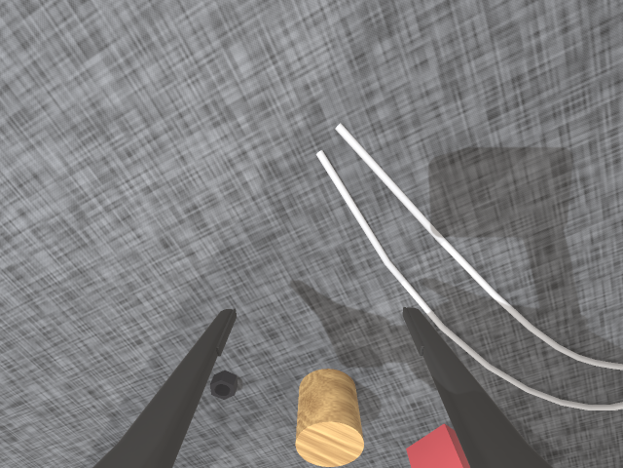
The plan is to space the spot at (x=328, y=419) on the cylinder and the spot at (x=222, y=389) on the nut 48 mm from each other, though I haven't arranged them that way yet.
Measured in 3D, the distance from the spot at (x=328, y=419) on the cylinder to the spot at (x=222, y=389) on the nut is 81 mm.
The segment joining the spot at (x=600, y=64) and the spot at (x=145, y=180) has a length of 223 mm.
